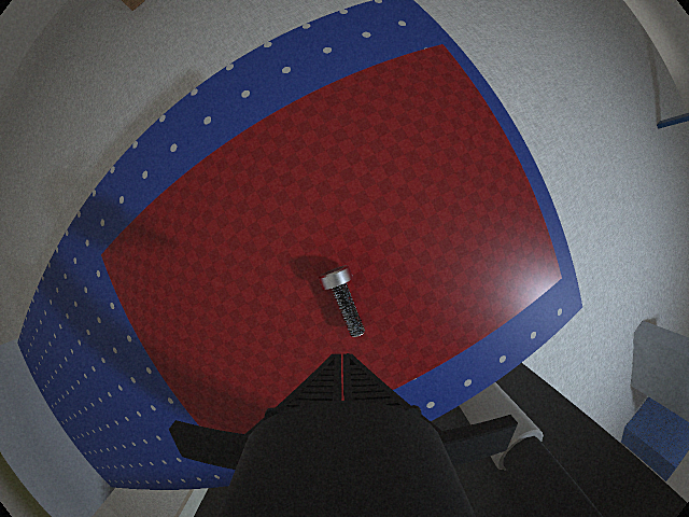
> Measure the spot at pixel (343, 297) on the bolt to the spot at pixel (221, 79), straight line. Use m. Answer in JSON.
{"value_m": 0.287}
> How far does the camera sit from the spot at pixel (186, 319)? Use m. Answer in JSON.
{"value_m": 0.263}
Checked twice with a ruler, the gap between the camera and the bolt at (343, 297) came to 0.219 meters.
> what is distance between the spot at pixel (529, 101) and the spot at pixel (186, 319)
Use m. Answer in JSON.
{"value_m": 1.276}
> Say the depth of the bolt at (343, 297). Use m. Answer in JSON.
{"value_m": 0.219}
